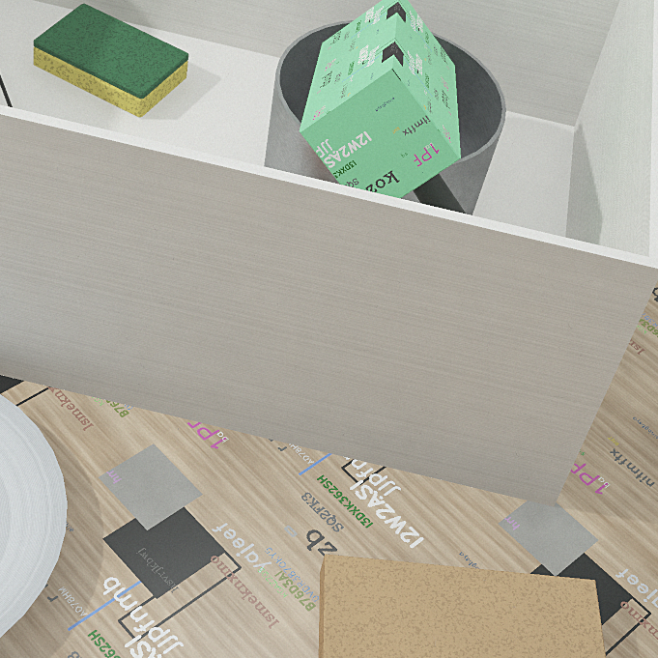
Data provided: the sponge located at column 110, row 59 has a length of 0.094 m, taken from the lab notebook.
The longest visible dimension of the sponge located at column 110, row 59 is 0.094 m.
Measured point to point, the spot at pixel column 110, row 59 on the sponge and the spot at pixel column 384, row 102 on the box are 0.288 m apart.
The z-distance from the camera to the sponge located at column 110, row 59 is 0.953 m.
